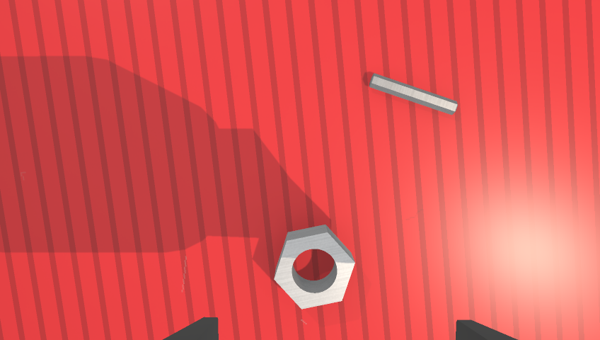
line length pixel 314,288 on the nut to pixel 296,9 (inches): 5
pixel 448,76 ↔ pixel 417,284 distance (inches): 3.9
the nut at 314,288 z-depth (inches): 8.7
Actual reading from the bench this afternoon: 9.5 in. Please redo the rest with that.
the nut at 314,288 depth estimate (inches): 9.5
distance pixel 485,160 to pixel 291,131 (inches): 4
